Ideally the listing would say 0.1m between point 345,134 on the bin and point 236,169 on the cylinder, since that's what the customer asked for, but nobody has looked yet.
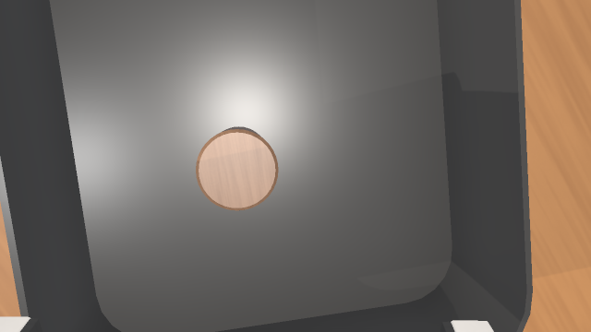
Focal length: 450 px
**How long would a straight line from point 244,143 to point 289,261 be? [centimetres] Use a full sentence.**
Measured in 3D, the distance from point 244,143 to point 289,261 is 9.7 cm.

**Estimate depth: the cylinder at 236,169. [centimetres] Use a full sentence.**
The camera is separated from the cylinder at 236,169 by 15.8 cm.

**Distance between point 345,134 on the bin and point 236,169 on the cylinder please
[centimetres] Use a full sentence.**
A straight line from point 345,134 on the bin to point 236,169 on the cylinder would be 8.8 cm long.

